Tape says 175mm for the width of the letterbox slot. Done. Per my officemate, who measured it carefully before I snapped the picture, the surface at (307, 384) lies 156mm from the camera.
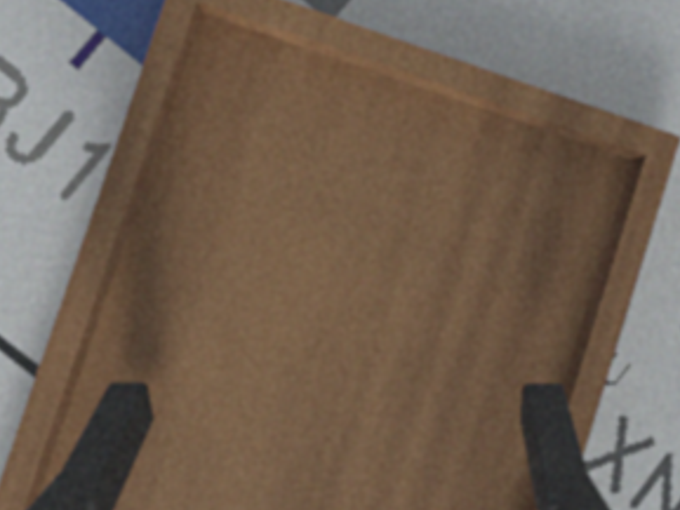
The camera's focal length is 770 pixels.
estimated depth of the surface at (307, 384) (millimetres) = 156
